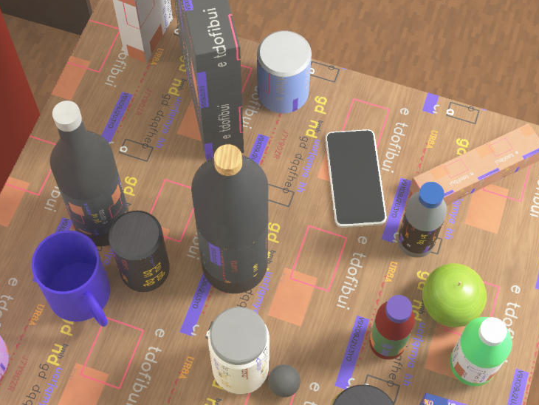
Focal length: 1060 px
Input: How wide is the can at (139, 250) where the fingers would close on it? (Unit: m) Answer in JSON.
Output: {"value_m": 0.06}
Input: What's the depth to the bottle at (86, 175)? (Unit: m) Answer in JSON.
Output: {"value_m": 1.25}
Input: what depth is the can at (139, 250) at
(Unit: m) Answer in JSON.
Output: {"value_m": 1.29}
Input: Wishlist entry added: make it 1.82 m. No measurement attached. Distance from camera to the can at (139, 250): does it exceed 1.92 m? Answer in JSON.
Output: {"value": false}
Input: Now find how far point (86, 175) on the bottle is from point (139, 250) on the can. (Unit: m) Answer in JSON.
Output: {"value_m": 0.12}
